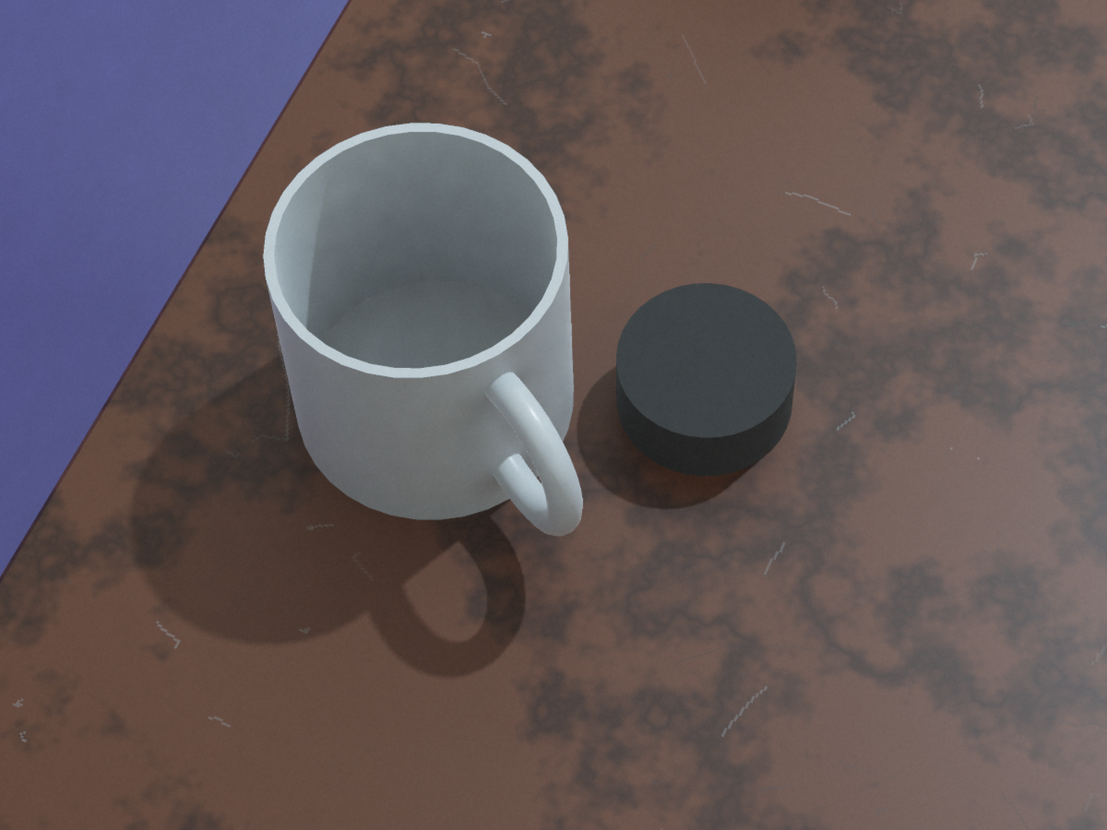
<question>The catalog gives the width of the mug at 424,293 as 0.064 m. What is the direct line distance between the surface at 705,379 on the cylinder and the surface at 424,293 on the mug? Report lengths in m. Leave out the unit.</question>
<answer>0.077</answer>
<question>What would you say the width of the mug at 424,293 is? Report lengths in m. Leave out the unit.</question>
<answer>0.064</answer>
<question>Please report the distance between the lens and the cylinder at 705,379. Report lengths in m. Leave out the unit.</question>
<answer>0.612</answer>
